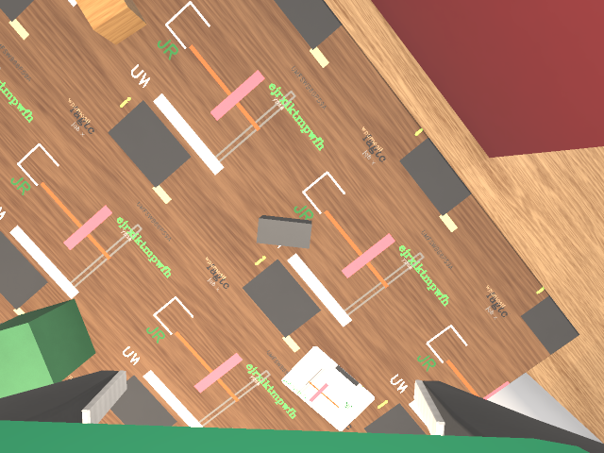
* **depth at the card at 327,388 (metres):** 0.38
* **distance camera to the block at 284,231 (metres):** 0.331
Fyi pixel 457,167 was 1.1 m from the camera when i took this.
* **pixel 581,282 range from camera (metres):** 1.139
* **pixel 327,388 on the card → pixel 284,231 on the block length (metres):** 0.173
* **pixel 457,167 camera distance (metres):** 1.1
